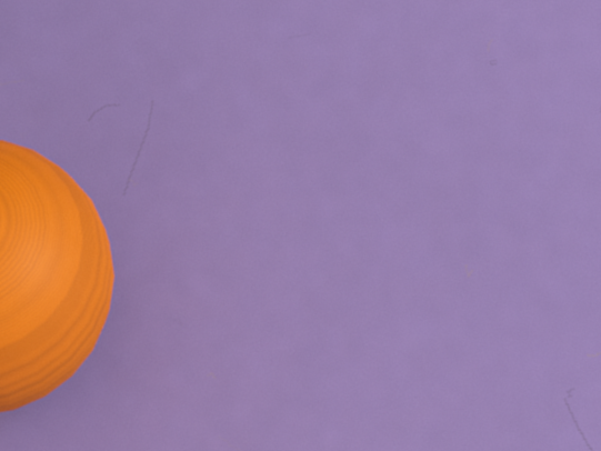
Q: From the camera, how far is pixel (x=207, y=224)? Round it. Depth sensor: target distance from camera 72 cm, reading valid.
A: 72 cm.
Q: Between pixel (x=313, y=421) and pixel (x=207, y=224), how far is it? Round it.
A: ~5 cm.
